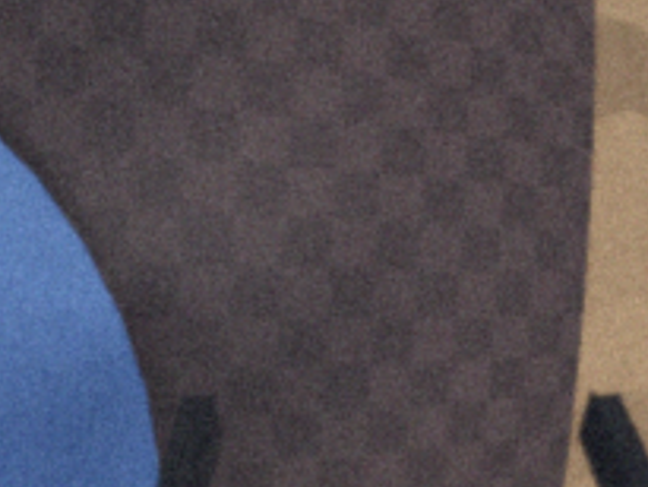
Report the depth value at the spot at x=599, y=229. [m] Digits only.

0.21

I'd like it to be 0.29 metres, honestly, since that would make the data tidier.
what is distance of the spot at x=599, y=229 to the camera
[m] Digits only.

0.21

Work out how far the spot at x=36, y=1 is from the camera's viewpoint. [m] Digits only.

0.15

